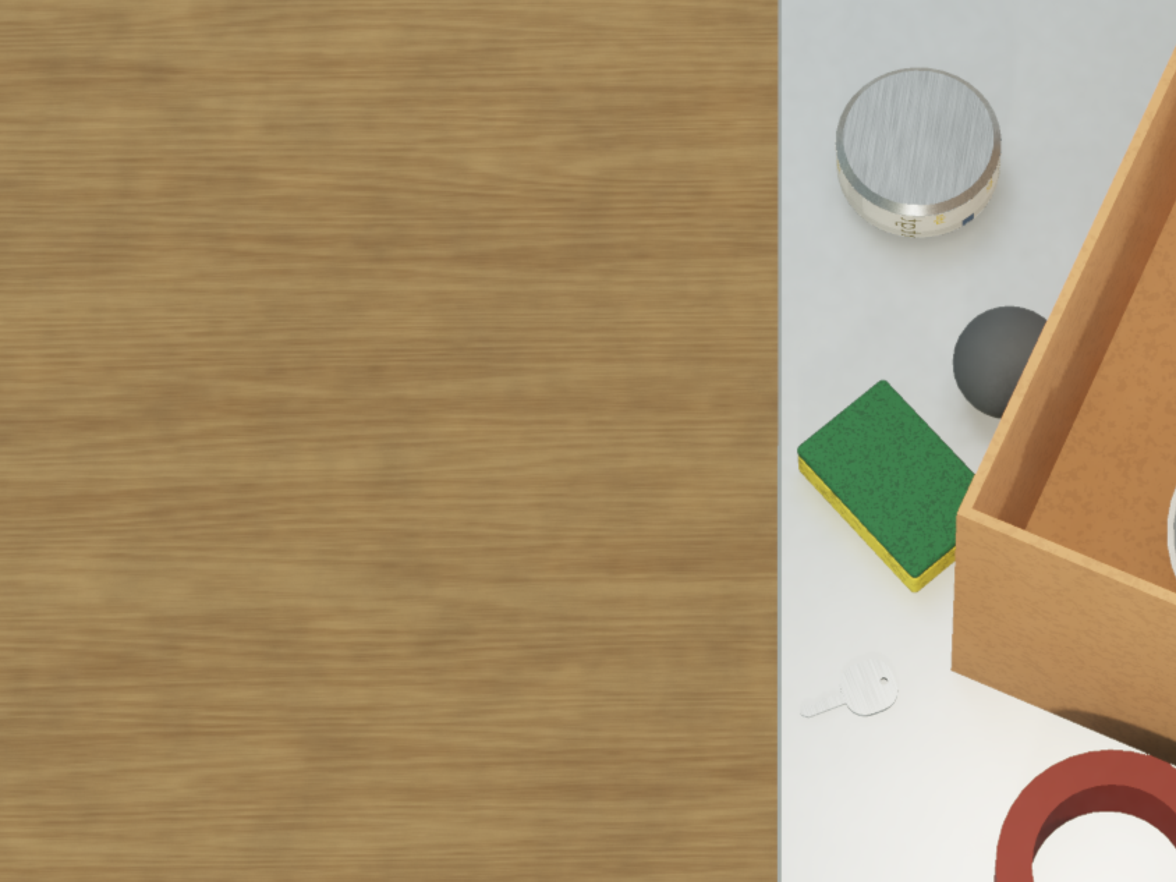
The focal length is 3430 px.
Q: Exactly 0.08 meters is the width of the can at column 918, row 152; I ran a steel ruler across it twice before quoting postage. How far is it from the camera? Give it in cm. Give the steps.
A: Real size ≈ 8.0 cm (given)
Endpoints: (836, 152), (999, 152)
Size in the image = 999 − 836 = 163 px
Distance = focal length × real size ÷ size in the image = 3430 × 8.0 ÷ 163 = 168.3 cm
